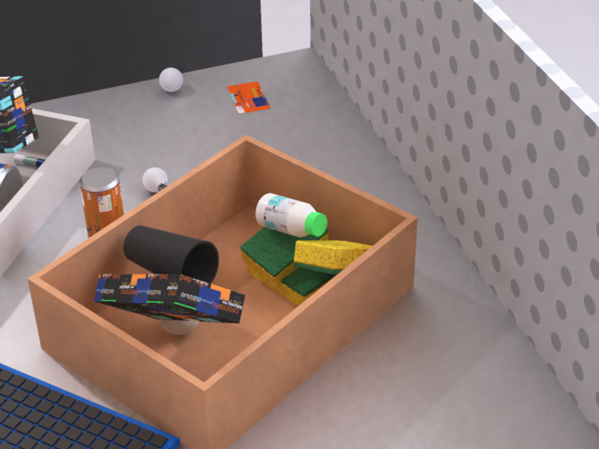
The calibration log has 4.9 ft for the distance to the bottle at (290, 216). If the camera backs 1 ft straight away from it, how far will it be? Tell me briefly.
It works out to 5.9 ft.
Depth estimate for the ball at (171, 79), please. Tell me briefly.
That's 6.2 ft.
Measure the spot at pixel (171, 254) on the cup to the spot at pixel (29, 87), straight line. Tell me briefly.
Straight line: 3.1 ft.
